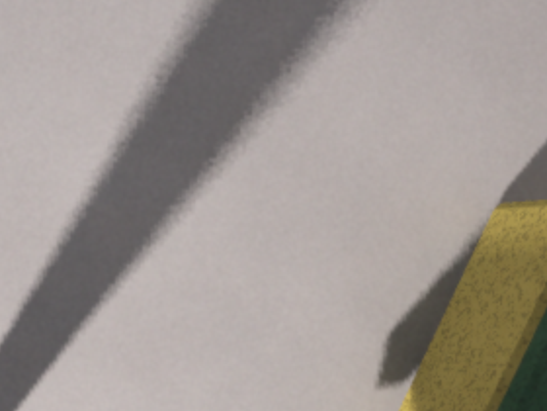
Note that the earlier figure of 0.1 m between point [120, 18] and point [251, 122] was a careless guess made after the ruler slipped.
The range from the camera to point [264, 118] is 0.146 m.
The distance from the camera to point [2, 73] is 0.134 m.
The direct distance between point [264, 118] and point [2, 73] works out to 0.05 m.
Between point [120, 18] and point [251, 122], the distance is 0.032 m.
